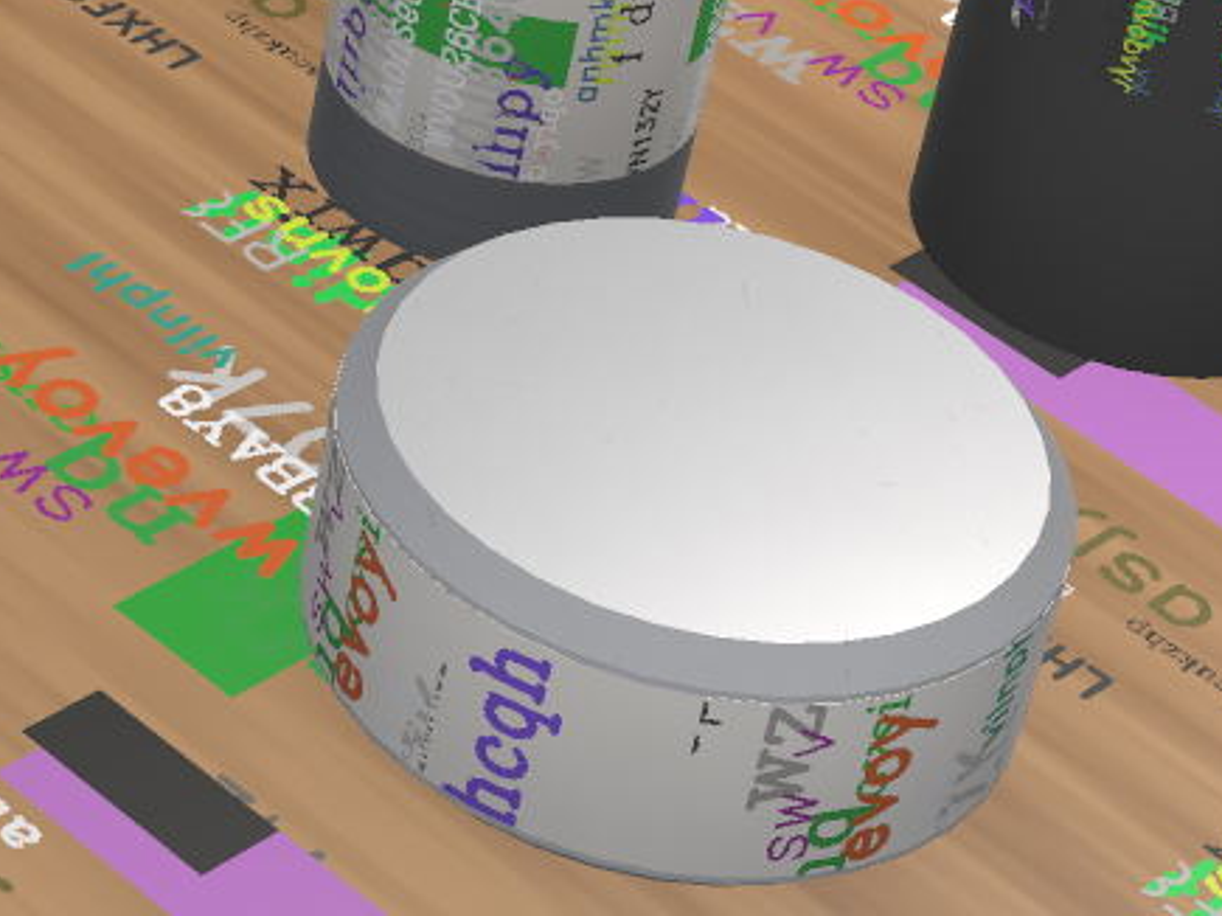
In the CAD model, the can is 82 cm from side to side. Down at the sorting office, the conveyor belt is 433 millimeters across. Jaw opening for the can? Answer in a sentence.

I think there's been a mix-up: it looks like 82 millimeters, not 82 cm.

